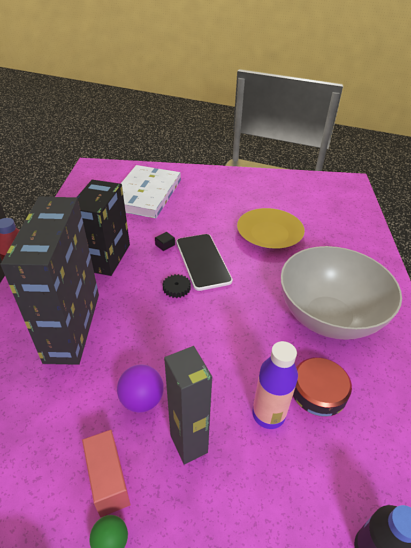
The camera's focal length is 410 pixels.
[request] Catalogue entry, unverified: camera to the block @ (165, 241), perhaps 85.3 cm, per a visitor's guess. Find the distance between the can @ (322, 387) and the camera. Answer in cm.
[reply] 60.3 cm
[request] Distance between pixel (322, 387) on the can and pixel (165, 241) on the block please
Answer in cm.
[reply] 43.3 cm
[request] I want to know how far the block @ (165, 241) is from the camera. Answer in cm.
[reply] 86.4 cm
